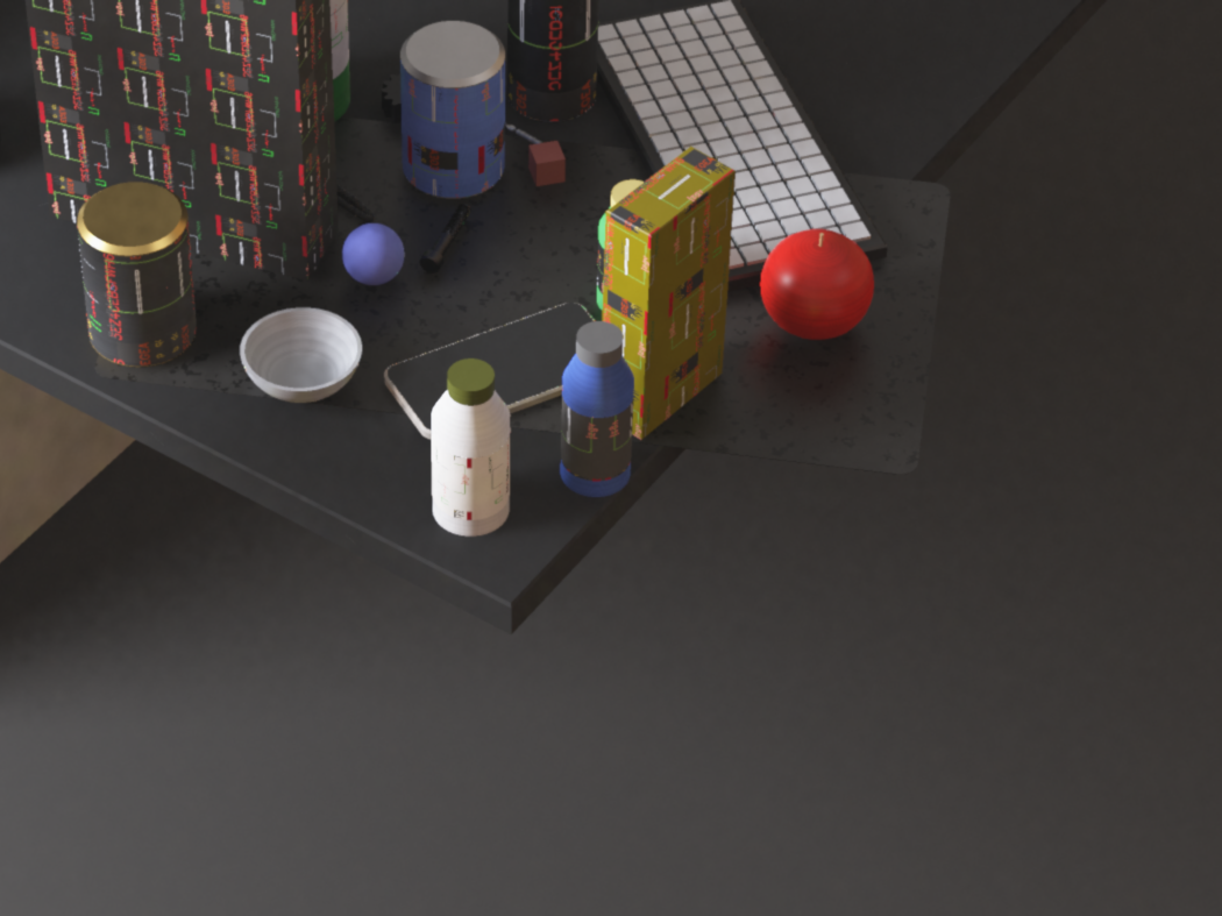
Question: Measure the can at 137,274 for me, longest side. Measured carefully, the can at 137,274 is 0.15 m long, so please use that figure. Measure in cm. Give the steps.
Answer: Physical span ≈ 15.0 cm, as given
Answer: 15.0 cm
